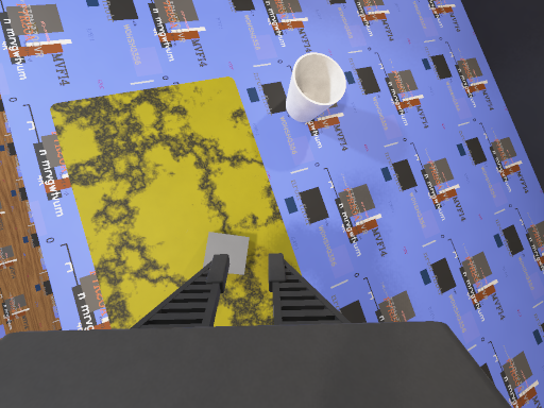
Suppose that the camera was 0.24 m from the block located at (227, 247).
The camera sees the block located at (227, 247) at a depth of 0.24 m.
